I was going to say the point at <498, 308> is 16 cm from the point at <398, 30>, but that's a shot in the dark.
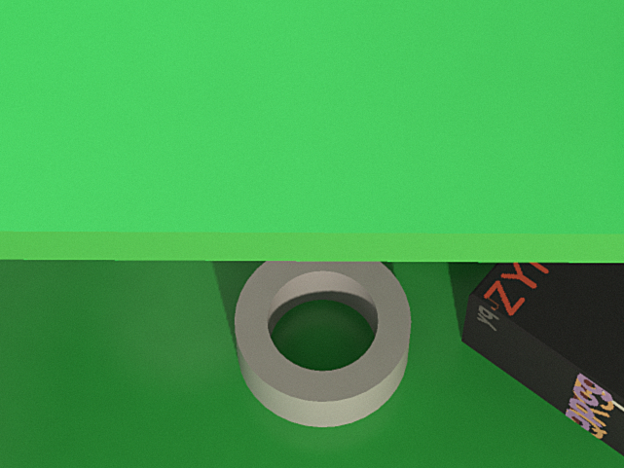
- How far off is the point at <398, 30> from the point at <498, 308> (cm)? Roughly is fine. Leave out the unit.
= 19
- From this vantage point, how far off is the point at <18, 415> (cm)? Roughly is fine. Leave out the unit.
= 52
